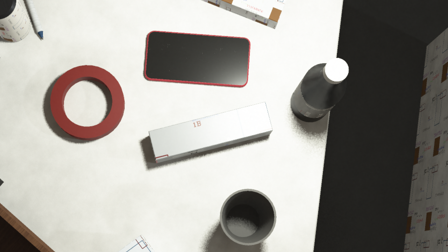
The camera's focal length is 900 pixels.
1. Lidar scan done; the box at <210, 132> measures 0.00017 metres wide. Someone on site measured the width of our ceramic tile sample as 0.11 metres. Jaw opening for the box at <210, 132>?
0.00017 metres can't be right. It looks like about 0.05 metres.
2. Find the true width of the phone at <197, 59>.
0.08 metres
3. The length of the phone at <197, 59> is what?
0.16 metres
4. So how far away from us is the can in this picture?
1.27 metres
